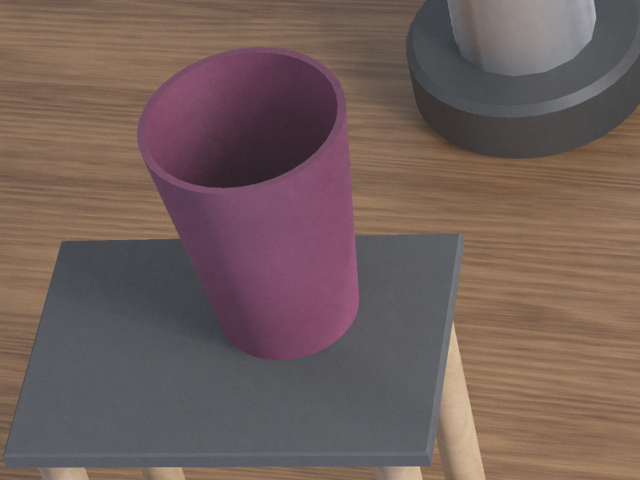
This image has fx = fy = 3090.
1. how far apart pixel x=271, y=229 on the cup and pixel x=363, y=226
35.8 centimeters
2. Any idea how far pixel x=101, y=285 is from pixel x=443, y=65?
32 centimeters
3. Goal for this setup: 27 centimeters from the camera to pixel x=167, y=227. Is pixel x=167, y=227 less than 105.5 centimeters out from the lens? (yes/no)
No
